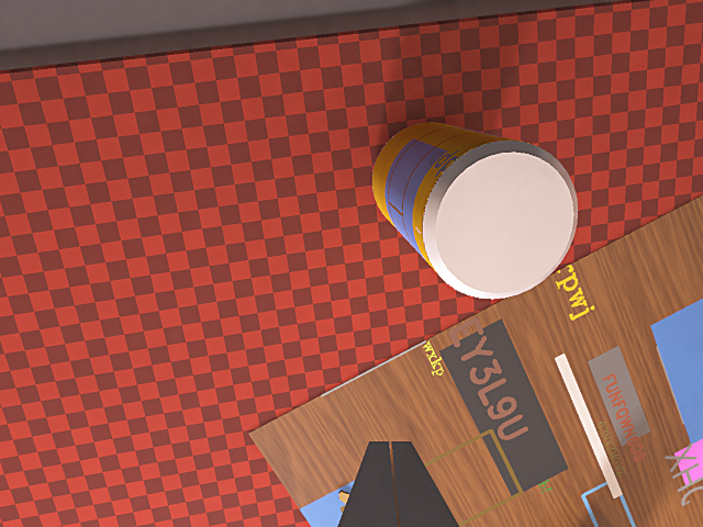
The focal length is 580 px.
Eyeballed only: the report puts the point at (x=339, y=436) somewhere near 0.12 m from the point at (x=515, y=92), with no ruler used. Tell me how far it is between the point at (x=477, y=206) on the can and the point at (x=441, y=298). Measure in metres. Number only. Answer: 0.151
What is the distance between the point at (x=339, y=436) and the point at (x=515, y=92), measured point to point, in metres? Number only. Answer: 0.245
